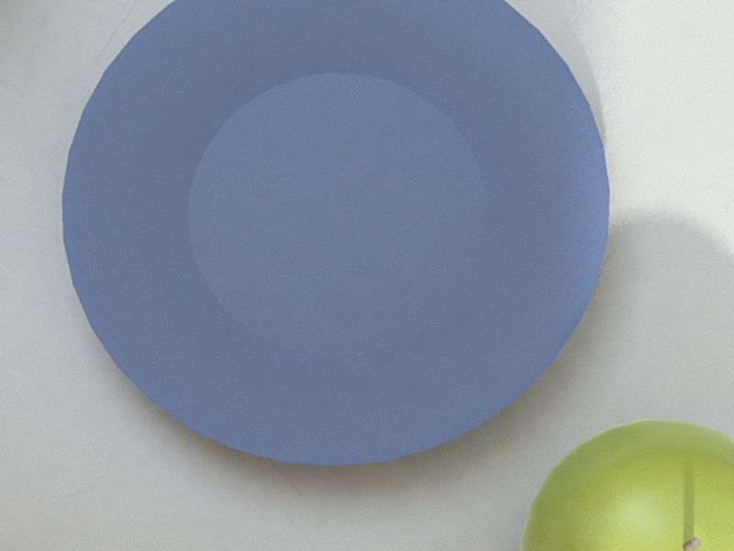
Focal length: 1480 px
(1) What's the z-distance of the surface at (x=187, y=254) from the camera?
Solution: 44.7 centimetres
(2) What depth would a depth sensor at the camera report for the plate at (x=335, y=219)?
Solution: 45 centimetres
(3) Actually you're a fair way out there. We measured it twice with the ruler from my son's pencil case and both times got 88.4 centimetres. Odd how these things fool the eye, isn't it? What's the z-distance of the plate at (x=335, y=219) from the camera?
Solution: 88.4 centimetres
